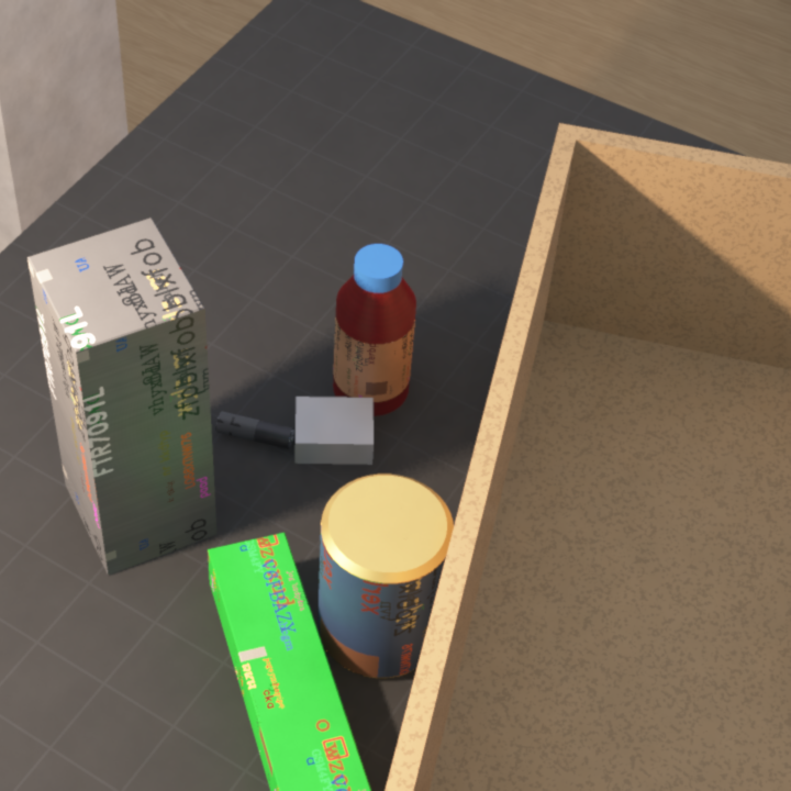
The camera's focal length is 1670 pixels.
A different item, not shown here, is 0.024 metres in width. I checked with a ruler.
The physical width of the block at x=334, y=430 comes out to 0.05 metres.
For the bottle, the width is 0.05 metres.
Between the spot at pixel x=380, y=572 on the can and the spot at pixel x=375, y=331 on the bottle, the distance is 0.199 metres.
